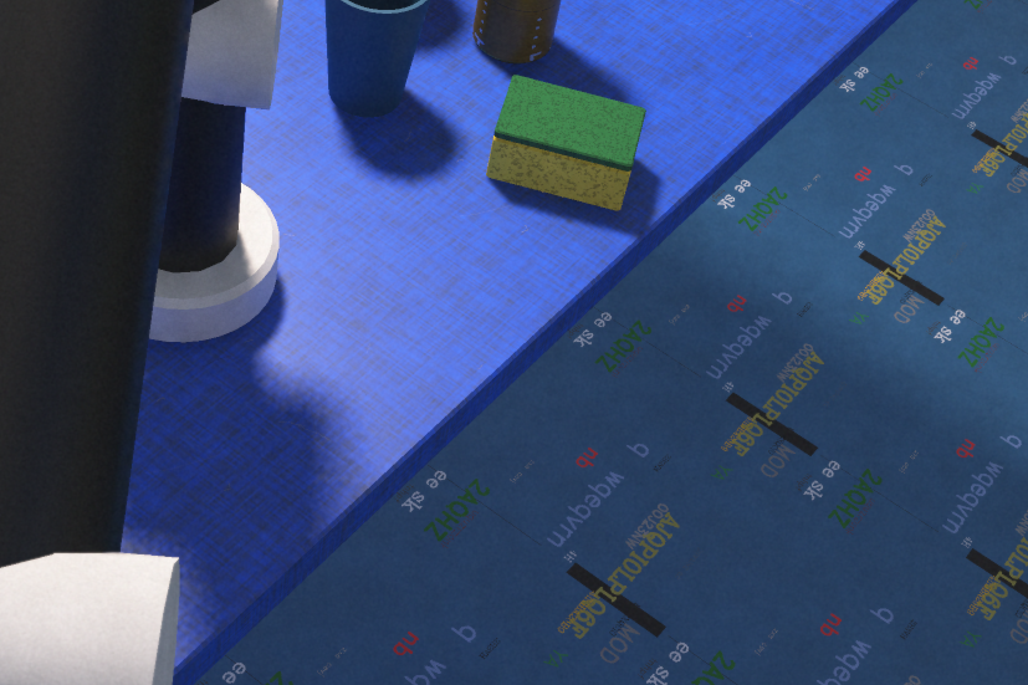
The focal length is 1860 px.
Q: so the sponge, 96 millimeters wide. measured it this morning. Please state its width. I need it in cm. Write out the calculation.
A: Physical size = 9.6 cm (from the question)
So the width is 9.6 cm.
